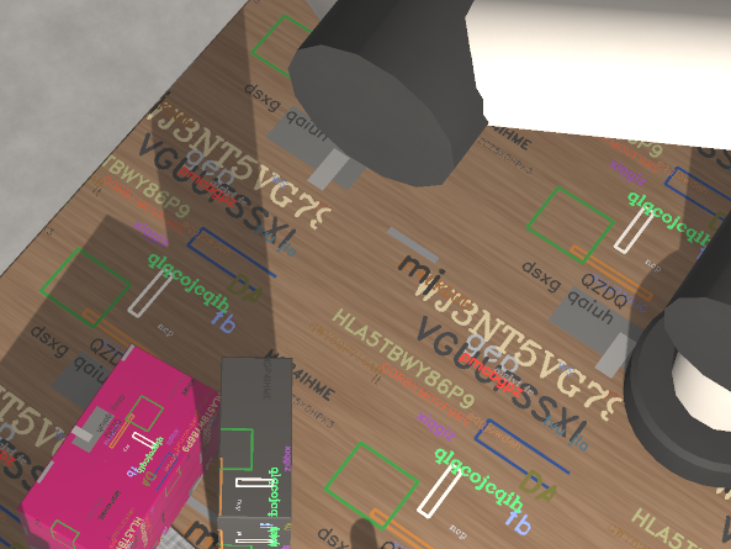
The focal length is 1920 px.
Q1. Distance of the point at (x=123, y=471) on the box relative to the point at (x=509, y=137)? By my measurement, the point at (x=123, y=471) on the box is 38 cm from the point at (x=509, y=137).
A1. 38 cm

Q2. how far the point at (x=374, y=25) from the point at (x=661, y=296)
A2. about 46.8 cm

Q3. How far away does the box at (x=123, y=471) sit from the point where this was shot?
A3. about 113.2 cm

